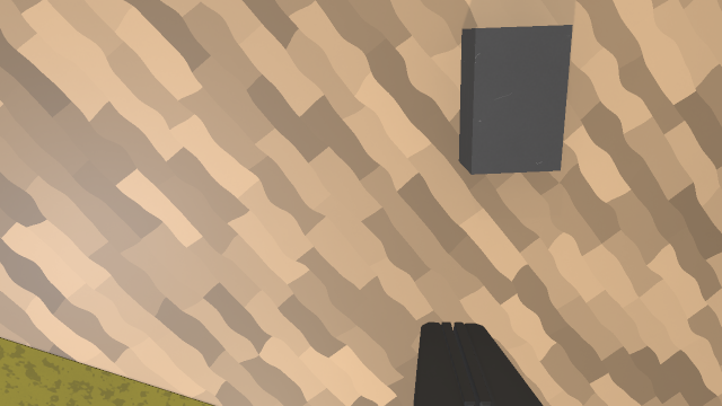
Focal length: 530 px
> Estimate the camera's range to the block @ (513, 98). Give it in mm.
177 mm
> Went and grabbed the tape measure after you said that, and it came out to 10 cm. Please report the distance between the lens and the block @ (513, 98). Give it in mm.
100 mm
